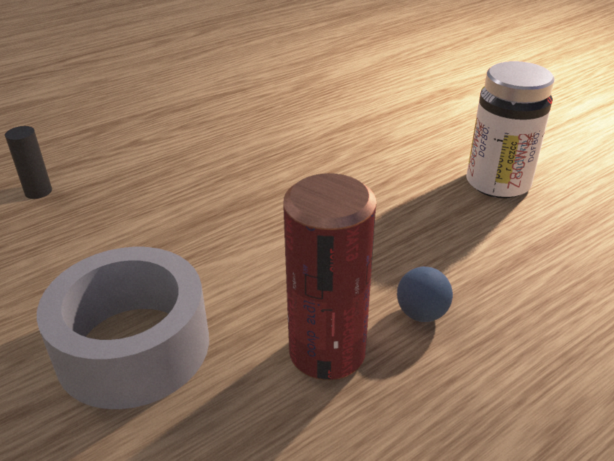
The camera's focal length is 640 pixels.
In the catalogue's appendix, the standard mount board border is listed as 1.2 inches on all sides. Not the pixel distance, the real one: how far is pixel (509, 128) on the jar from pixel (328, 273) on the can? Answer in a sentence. They're about 10.4 inches apart.
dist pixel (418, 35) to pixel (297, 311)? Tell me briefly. Somewhere around 25.2 inches.
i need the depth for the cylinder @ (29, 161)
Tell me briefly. 22.6 inches.
